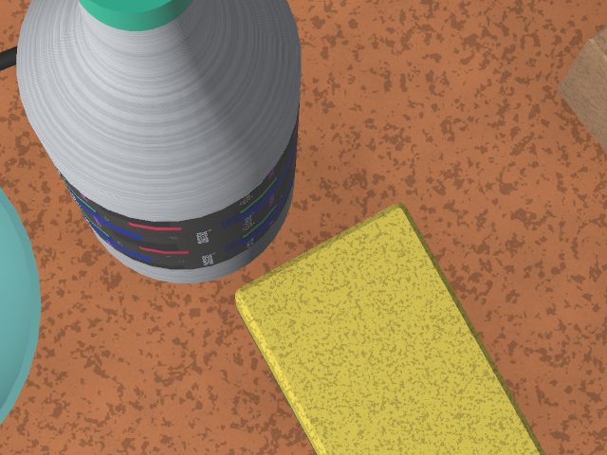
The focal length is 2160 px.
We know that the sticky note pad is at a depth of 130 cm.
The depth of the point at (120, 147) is 54.9 cm.
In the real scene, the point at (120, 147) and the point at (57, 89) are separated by 2.2 cm, point to point.
